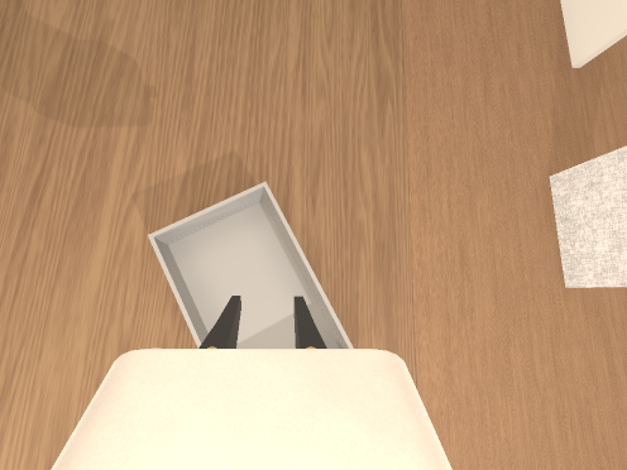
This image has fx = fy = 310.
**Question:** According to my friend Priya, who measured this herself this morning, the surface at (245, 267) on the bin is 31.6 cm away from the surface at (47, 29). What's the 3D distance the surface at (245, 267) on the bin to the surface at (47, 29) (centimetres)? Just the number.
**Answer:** 31.6

